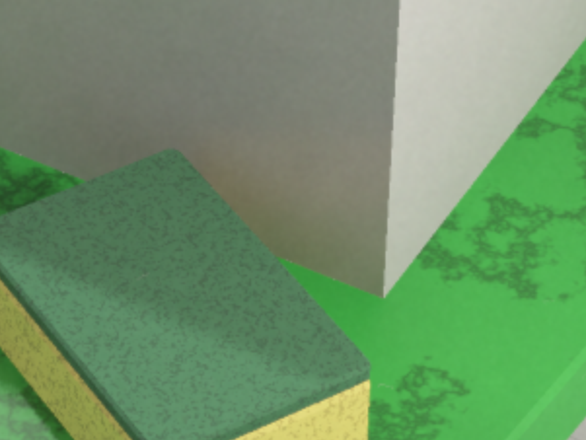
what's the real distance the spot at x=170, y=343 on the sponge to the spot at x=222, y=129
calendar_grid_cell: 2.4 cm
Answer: Looks like 8 cm.
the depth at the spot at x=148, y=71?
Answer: Estimated at 97.1 cm.
